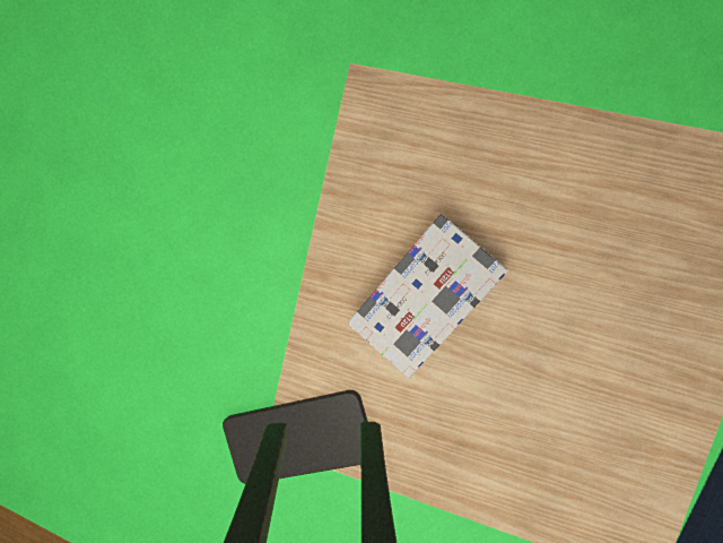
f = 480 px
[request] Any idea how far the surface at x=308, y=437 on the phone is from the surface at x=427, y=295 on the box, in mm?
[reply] 192mm
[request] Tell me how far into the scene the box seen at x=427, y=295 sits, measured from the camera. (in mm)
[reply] 405mm
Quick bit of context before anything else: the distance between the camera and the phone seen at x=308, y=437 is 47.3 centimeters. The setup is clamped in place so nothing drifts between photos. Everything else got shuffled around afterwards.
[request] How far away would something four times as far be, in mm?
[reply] 1892mm
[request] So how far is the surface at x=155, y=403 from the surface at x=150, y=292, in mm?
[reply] 121mm
